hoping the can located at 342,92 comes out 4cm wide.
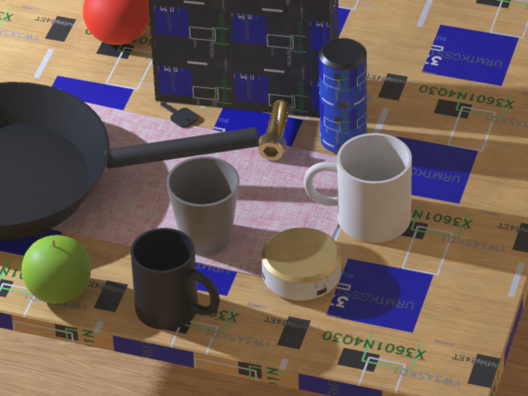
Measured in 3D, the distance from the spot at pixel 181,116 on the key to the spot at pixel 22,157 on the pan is 19cm.
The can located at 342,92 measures 5cm across.
